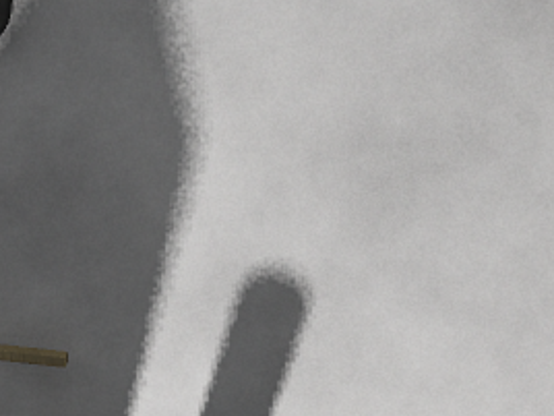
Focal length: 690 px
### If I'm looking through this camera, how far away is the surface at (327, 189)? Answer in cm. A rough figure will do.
22 centimetres

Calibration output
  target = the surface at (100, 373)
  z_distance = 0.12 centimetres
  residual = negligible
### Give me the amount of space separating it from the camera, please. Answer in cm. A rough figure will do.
I think there's been a mix-up: it looks like 22 centimetres, not 0.12 centimetres.

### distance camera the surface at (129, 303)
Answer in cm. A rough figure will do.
22 centimetres

